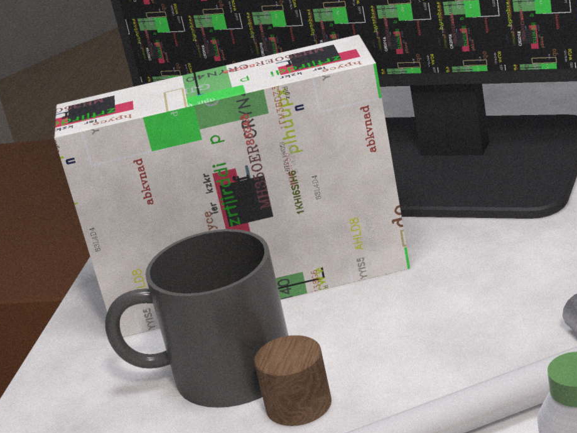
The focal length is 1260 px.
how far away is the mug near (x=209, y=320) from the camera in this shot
about 812 mm
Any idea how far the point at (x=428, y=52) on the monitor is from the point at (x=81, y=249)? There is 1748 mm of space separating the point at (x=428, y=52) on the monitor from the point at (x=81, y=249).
1748 mm
